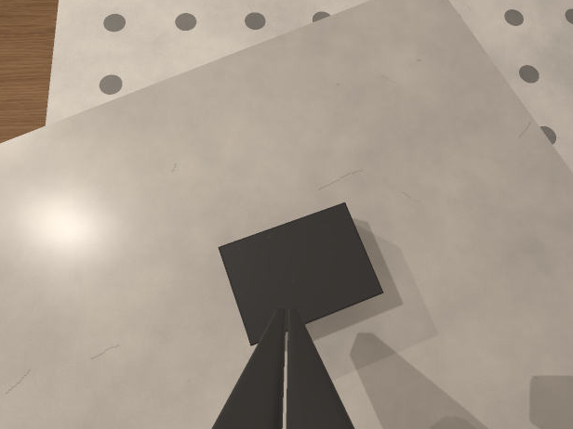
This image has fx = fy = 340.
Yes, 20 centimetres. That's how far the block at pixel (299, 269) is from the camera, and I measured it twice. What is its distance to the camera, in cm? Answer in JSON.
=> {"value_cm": 20}
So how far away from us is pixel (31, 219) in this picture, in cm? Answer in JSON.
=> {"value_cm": 23}
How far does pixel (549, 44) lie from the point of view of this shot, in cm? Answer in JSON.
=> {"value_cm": 29}
